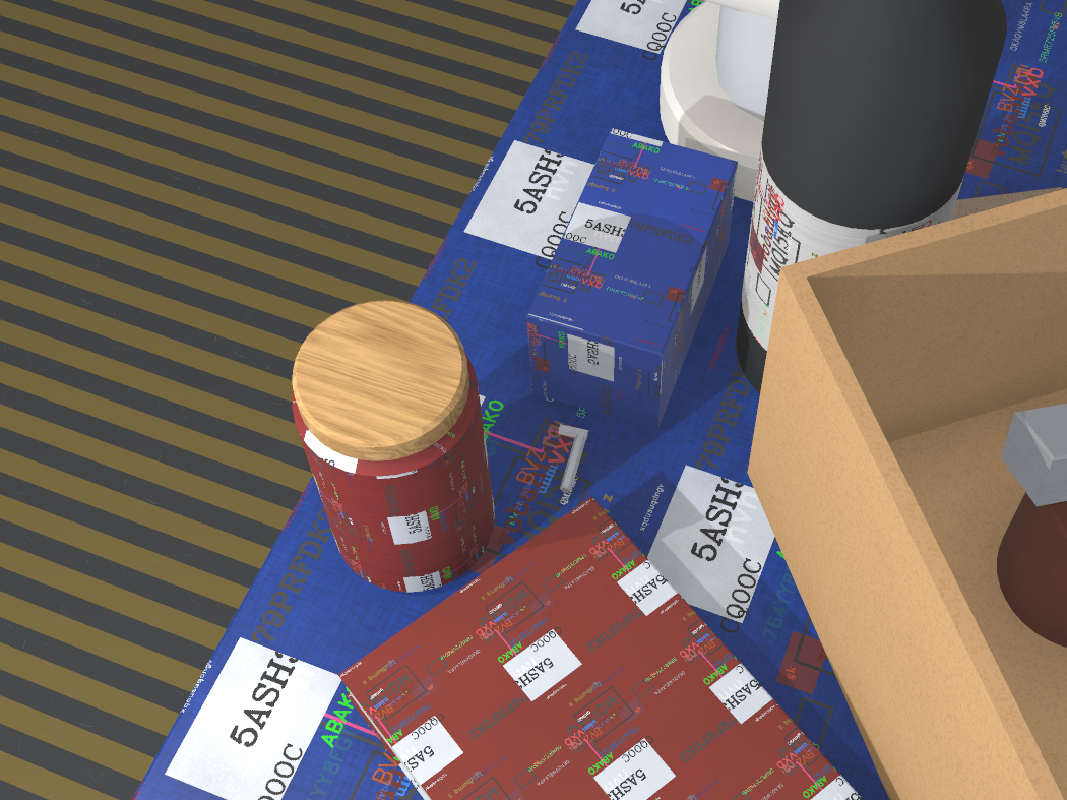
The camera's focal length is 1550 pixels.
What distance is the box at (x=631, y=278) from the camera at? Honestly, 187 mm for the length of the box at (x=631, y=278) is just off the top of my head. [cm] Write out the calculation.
Real span ≈ 13.9 cm
Endpoints: (579, 406), (678, 145)
Span in the image = √((678 − 579)² + (406 − 145)²) = 279 px
Depth = focal length × real span / span in the image = 1550 × 13.9 / 279 = 77.2 cm
